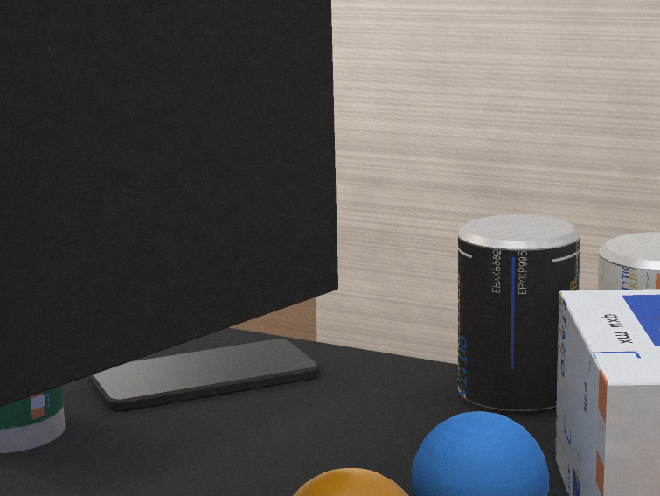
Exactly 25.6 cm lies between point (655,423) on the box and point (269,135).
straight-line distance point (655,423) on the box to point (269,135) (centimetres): 25.6
